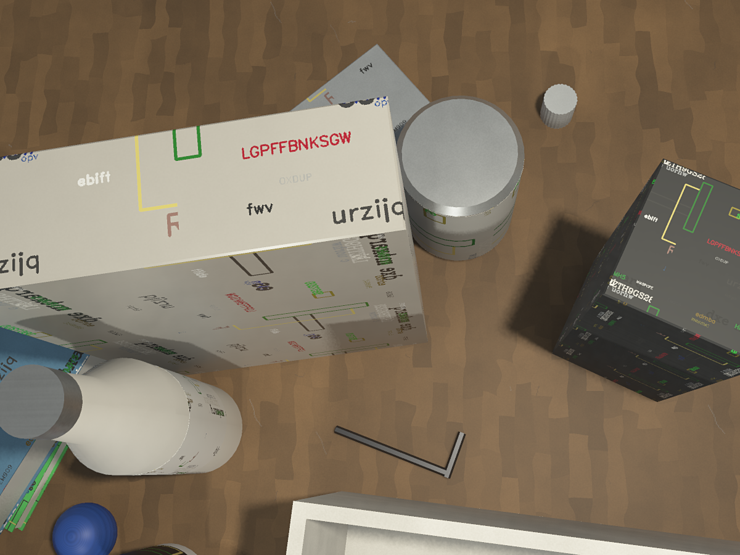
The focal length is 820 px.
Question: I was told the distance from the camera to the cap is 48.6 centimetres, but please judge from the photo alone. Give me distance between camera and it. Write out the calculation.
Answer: Real span: about 2.2 cm
Edges: (543, 102), (574, 110)
Span in the image = sqrt((574 - 543)^2 + (110 - 102)^2) = 32 px
Distance = focal length * real span / span in the image = 820 * 2.2 / 32 = 56.4 cm
